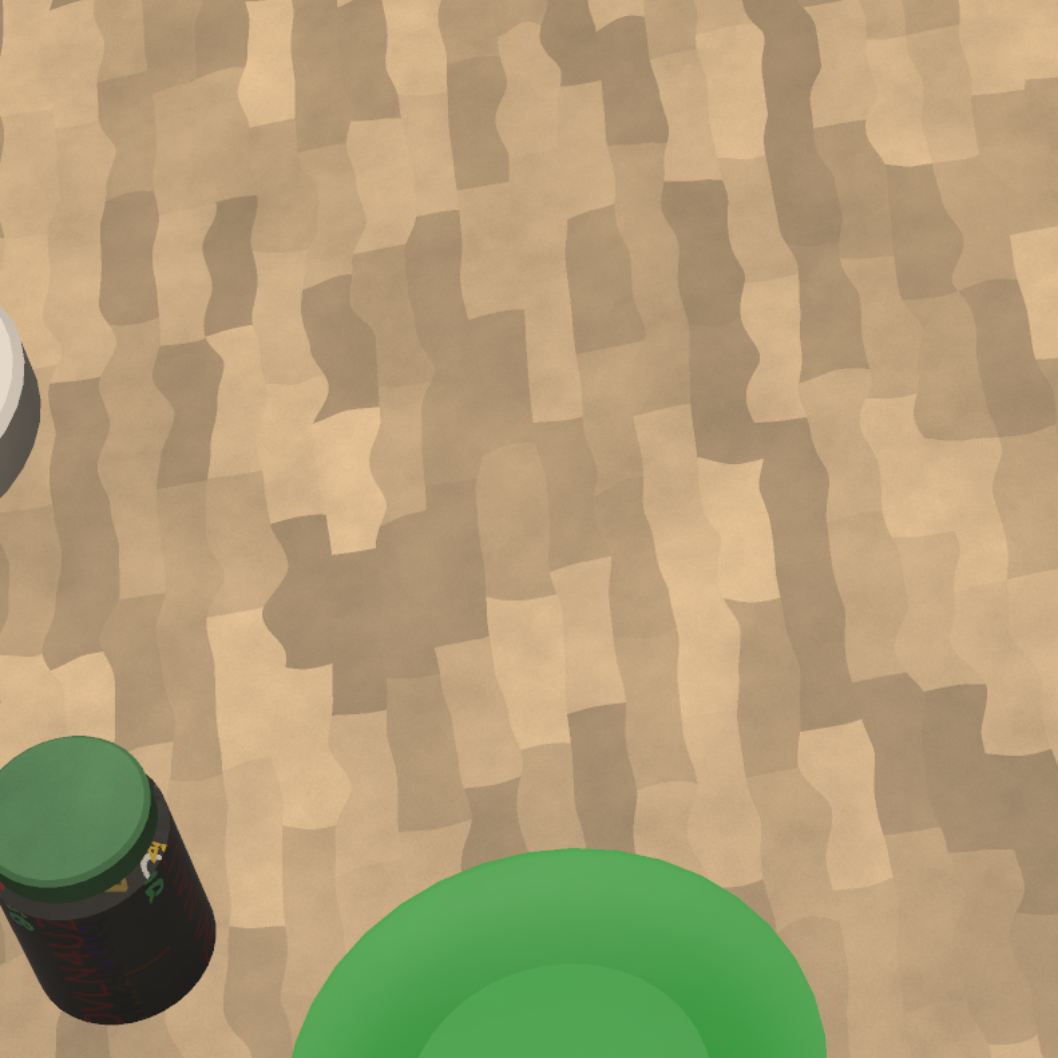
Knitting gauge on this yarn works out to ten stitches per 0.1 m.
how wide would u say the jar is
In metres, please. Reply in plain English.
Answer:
The span of the jar from edge to edge is 0.07 m.
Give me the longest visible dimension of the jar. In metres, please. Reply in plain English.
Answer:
Along its longest axis, the jar measures 0.12 m.
